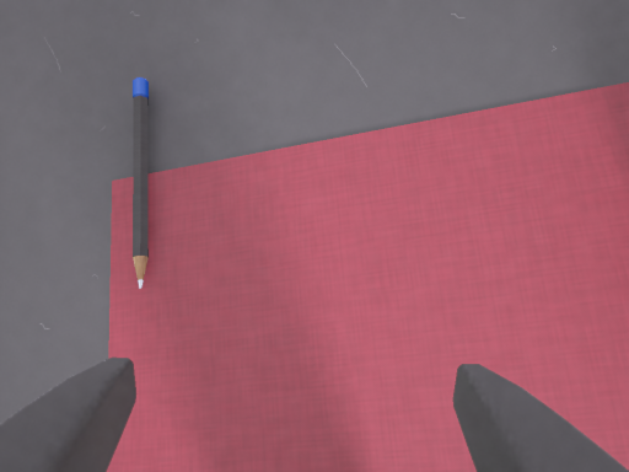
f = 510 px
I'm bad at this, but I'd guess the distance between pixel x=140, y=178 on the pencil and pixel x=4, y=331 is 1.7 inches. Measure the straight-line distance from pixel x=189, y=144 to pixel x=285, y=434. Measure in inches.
5.1 inches
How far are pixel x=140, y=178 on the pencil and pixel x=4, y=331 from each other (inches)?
3.6 inches
